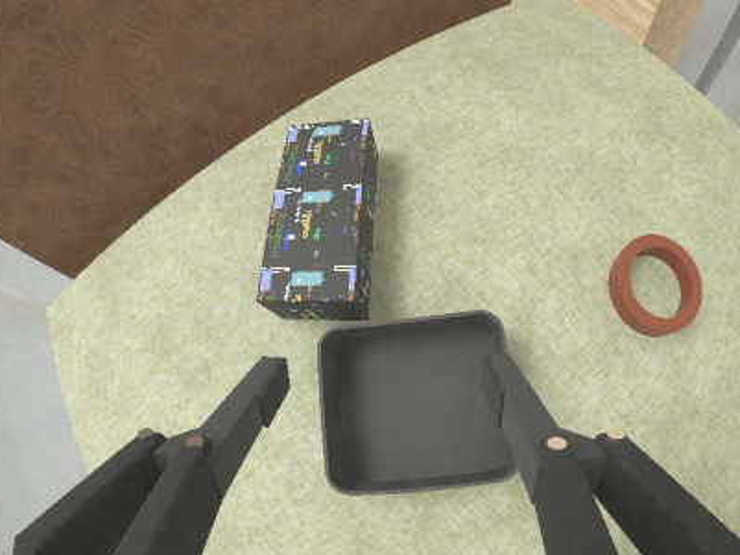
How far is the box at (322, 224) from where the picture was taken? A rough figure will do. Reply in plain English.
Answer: Looks like 35 centimetres.
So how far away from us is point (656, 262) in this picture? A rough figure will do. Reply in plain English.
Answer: The camera is 34 centimetres from point (656, 262).
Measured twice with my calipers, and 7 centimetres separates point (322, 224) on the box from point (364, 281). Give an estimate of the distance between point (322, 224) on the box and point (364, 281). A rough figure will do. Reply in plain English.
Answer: 7 centimetres
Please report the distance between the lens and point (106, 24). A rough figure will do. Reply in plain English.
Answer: The camera is 37 centimetres from point (106, 24).
